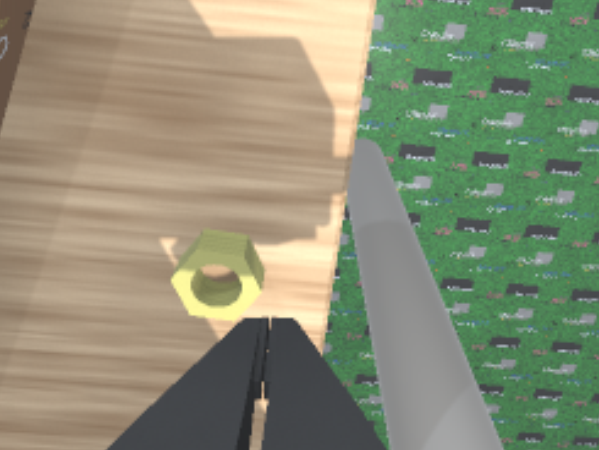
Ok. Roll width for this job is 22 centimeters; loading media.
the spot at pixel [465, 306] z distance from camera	120 centimeters
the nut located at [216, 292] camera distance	17 centimeters
